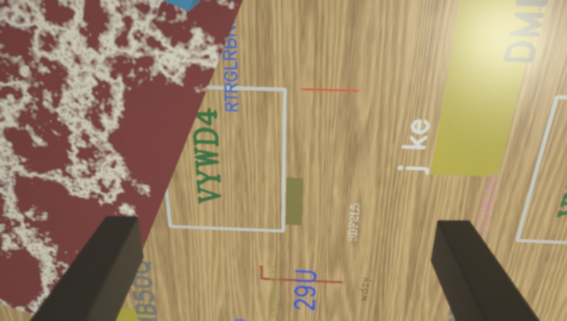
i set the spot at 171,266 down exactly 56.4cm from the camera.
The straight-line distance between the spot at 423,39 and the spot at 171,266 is 36cm.
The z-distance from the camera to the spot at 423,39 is 43.2cm.
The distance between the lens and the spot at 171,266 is 56.4cm.
